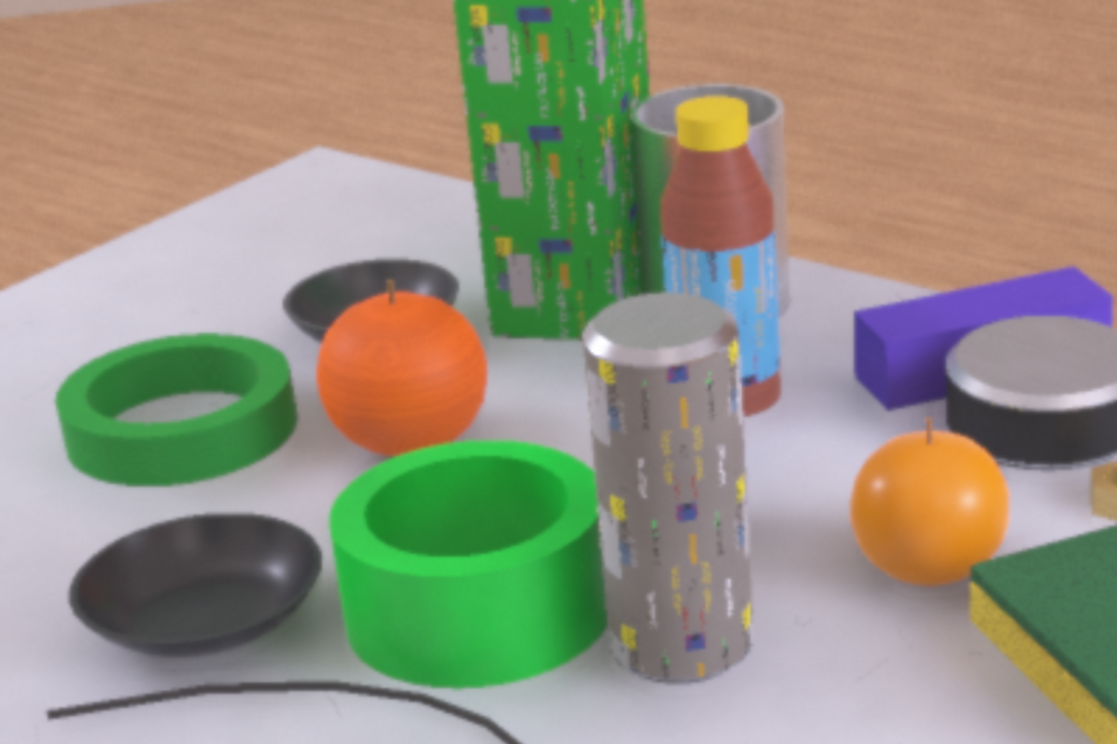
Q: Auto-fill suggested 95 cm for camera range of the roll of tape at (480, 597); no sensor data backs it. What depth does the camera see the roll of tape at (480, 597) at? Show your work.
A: Actual size ≈ 9.6 cm
Edge pixels: (336, 576), (601, 552)
Apparent size = √((601 - 336)² + (576 - 552)²) = 266 px
Focal length ≈ 2270 px
Distance from the camera = focal length · actual size / apparent size = 2270 · 9.6 / 266 = 81.9 cm
